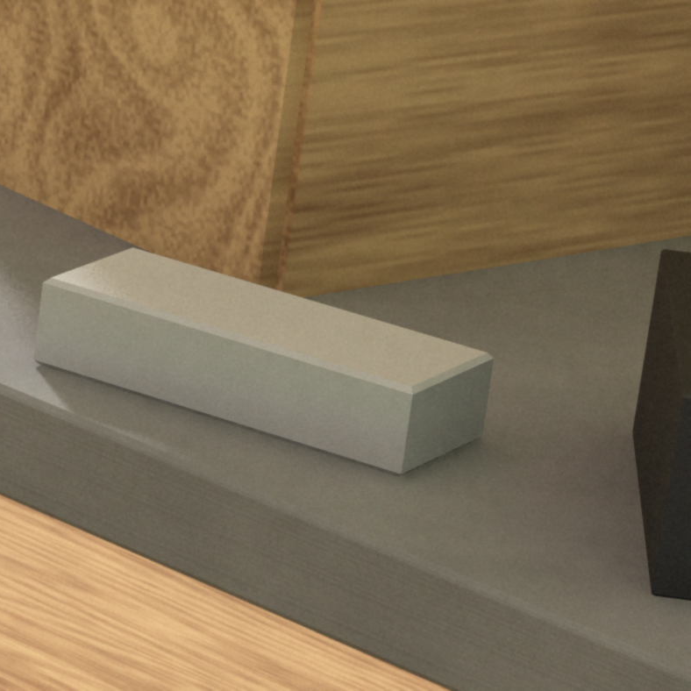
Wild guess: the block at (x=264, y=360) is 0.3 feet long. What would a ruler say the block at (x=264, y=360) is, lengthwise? 0.4 feet
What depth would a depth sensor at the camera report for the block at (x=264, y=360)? 4.4 feet
